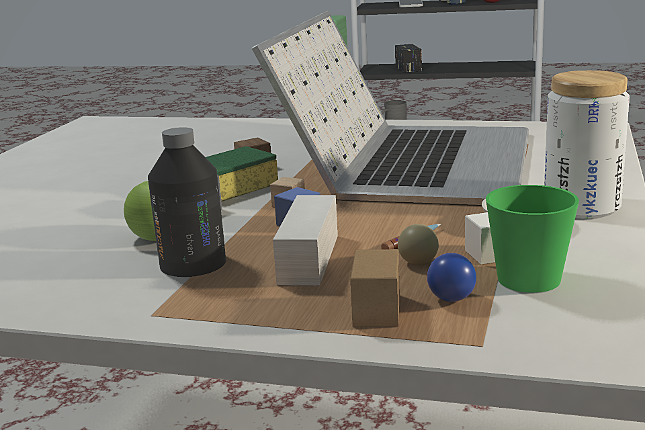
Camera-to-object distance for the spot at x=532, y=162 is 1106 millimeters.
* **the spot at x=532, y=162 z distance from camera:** 1106 millimeters
